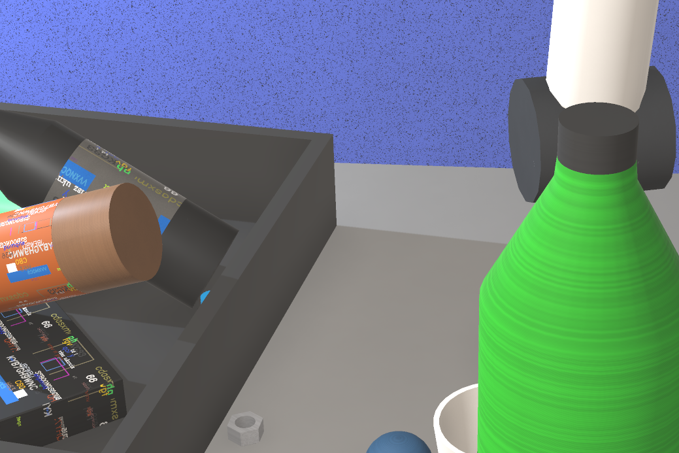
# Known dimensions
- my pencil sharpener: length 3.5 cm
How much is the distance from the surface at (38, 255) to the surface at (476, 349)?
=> 28.5 cm
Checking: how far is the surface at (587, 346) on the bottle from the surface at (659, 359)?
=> 3 cm
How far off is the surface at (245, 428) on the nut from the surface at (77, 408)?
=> 10.1 cm
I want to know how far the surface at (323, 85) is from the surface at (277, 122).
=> 6.4 cm
